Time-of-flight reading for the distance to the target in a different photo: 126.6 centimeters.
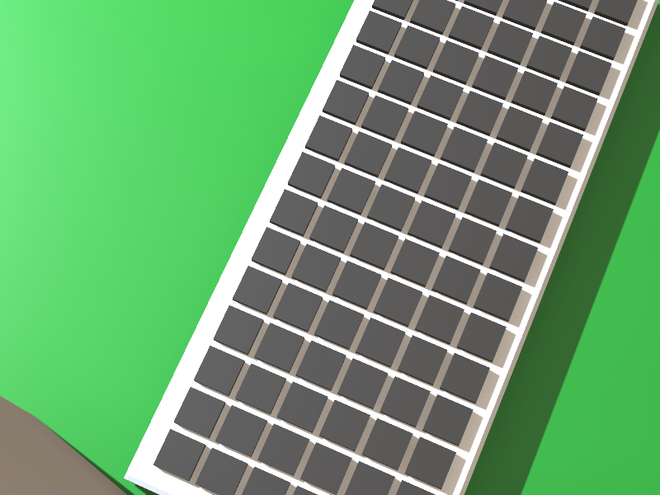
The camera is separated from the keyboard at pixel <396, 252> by 48.7 centimeters.
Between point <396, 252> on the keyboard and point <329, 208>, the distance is 3.5 centimeters.
